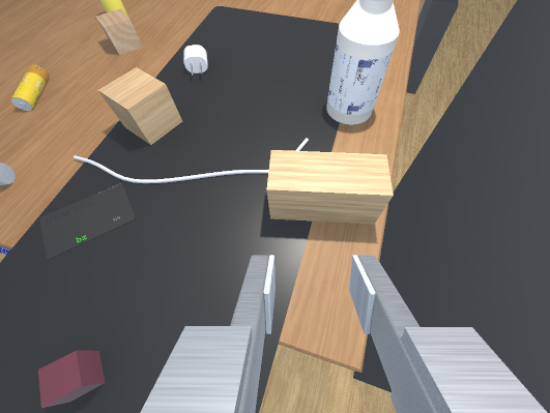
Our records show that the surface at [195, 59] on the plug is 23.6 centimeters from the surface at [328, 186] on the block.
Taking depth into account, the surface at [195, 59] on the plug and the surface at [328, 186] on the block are 23.6 centimeters apart.
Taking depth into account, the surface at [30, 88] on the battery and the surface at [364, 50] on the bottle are 34.1 centimeters apart.
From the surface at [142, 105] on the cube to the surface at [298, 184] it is 16.1 centimeters.
